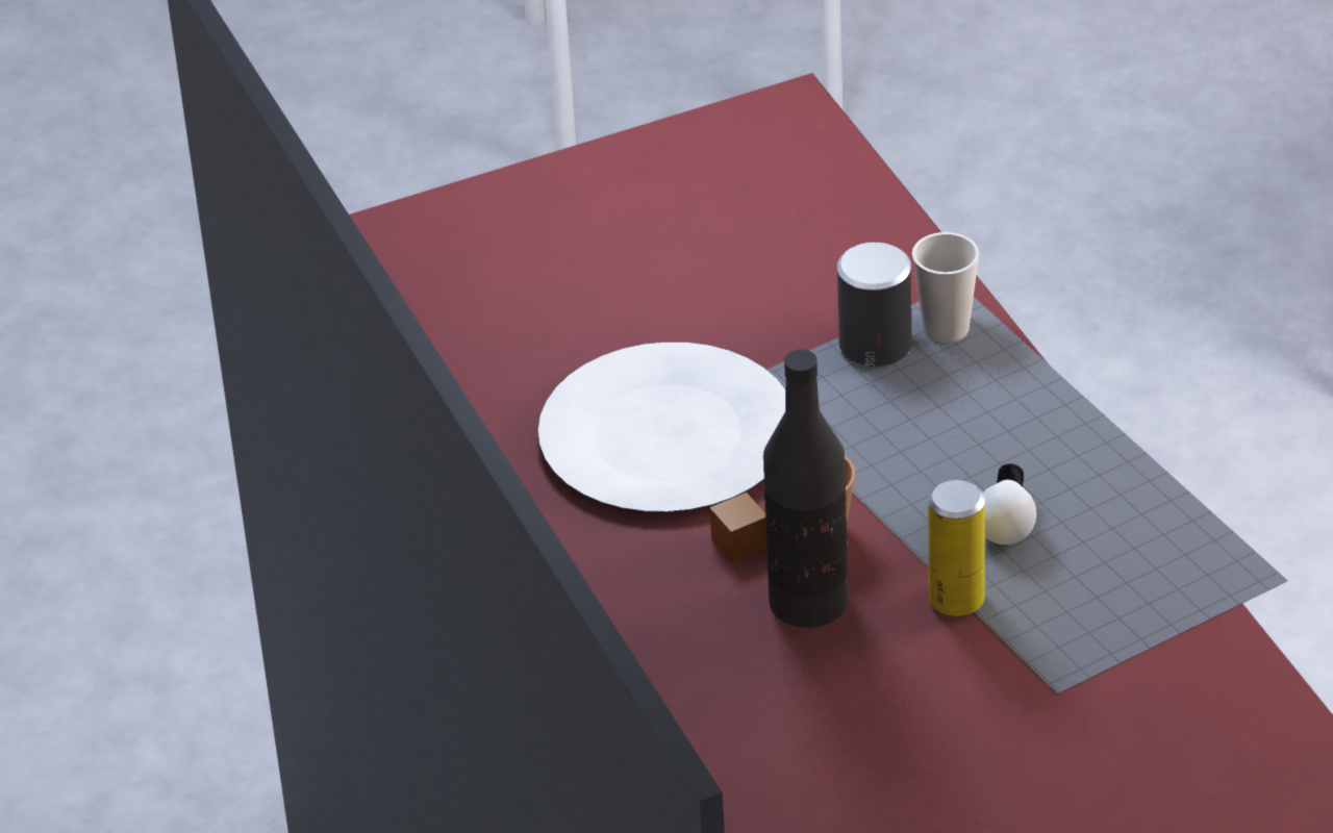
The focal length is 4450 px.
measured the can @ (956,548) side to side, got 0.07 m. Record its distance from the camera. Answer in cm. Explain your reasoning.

Real size: about 7.0 cm (given)
Opposite edges: (928, 548), (984, 548)
Size in the image = 984 - 928 = 56 px
Depth = focal length * real size / size in the image = 4450 * 7.0 / 56 = 556.2 cm
